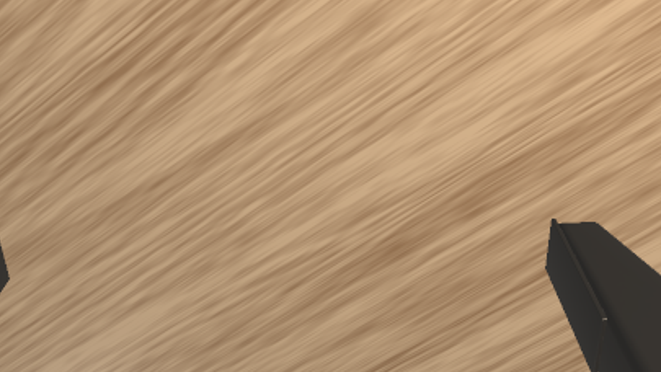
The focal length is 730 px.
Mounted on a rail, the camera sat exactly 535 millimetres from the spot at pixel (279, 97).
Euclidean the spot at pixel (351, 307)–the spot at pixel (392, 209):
101 millimetres
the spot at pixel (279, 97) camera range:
535 millimetres
